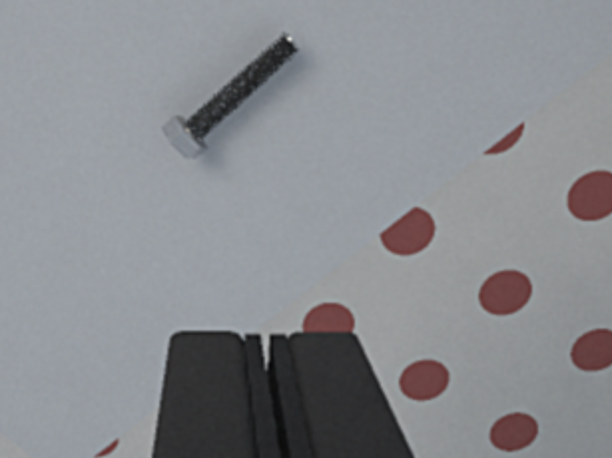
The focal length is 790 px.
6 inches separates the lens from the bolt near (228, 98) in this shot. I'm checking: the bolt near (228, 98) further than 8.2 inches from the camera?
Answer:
No.
